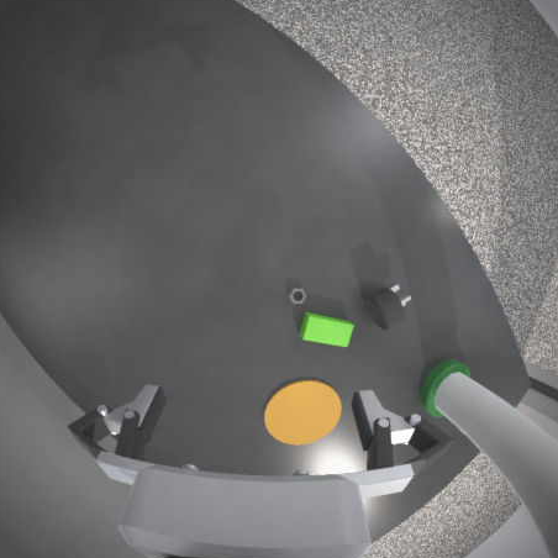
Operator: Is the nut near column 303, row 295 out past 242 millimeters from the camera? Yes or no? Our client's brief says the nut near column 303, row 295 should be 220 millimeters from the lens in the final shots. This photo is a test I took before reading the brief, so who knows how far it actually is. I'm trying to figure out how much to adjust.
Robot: Yes.
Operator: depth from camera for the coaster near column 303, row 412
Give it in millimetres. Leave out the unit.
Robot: 317
